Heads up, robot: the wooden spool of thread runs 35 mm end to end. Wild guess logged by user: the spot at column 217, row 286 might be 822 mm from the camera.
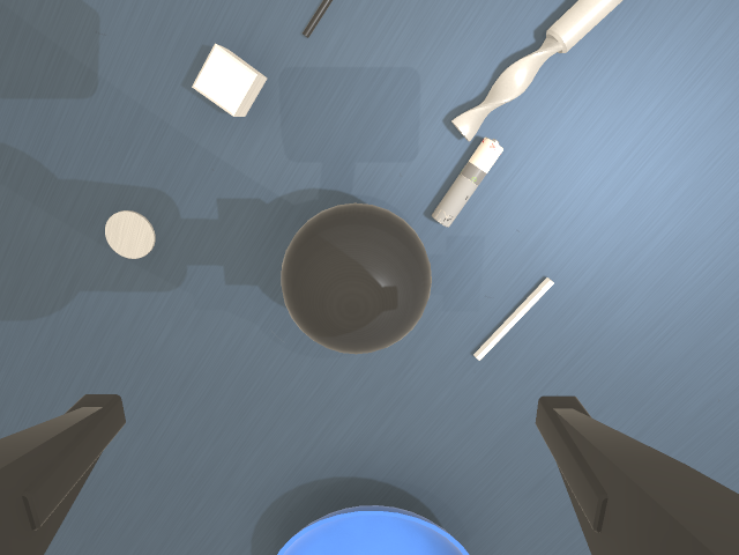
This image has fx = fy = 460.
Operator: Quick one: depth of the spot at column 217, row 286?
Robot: 244 mm
